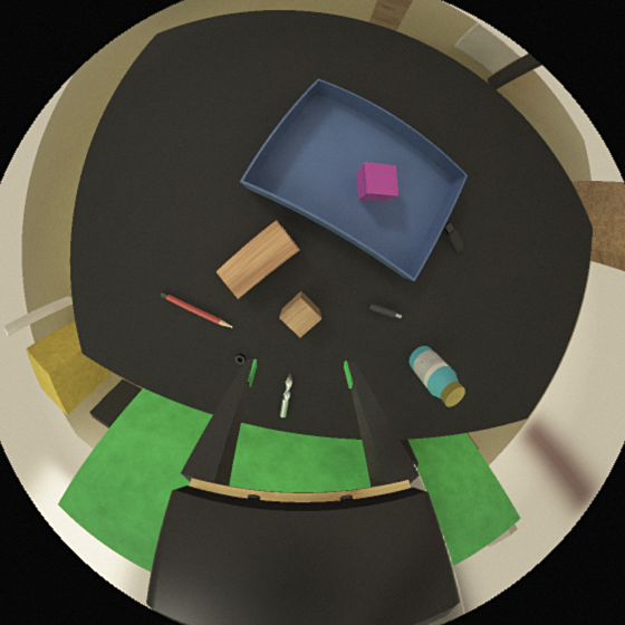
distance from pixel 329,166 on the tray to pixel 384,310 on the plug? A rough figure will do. 19 cm
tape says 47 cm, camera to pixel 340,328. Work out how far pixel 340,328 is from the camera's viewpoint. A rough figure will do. 47 cm
